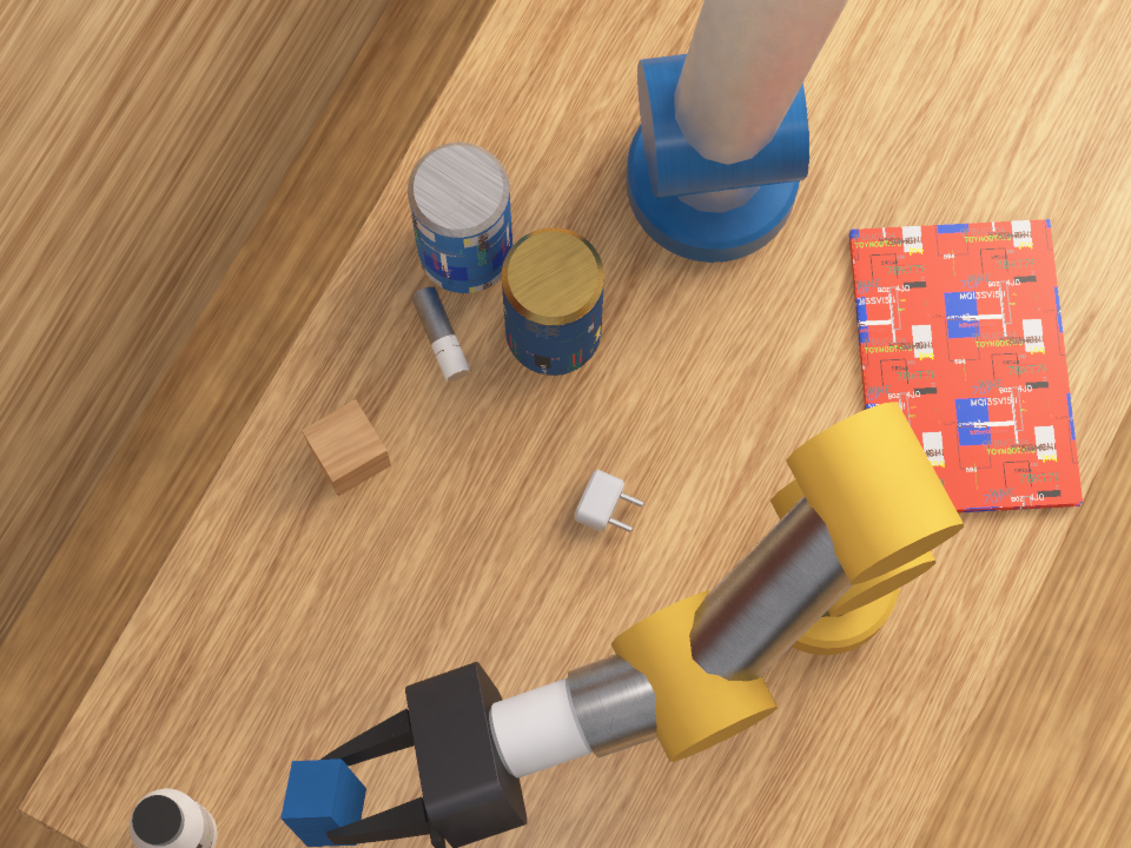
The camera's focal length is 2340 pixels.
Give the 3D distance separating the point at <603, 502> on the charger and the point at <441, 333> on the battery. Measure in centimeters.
16cm
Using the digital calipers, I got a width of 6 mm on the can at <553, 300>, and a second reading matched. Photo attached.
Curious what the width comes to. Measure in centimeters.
That 6 mm doesn't fit this picture. I'd estimate 6cm.
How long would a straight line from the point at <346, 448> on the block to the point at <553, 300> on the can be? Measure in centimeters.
18cm
